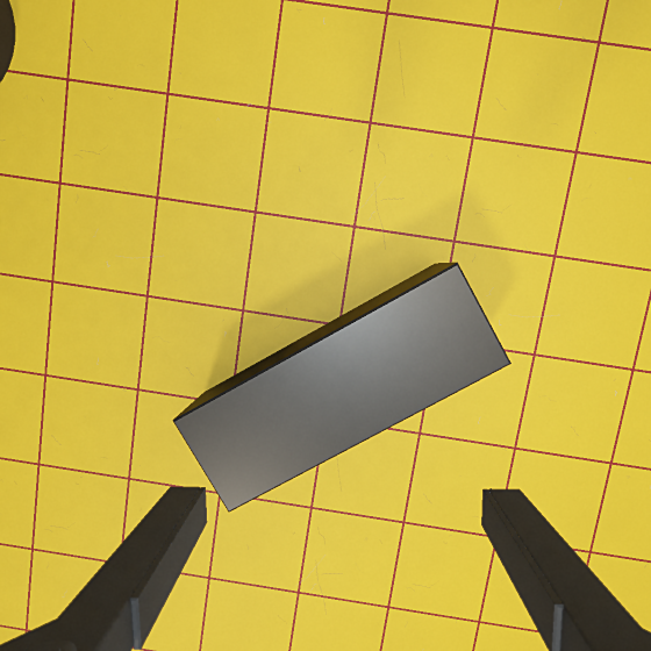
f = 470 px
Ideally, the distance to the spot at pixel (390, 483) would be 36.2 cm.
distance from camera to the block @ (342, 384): 22.9 cm.
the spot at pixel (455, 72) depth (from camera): 26.4 cm.
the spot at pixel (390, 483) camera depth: 29.4 cm.
